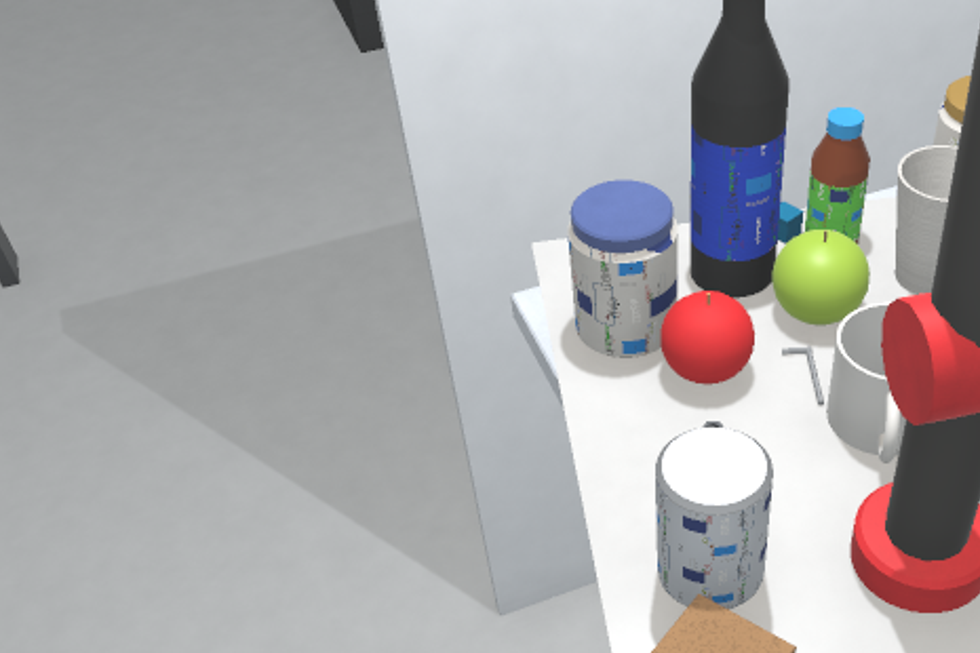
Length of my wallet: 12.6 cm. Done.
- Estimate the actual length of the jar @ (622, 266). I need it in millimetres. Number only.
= 141
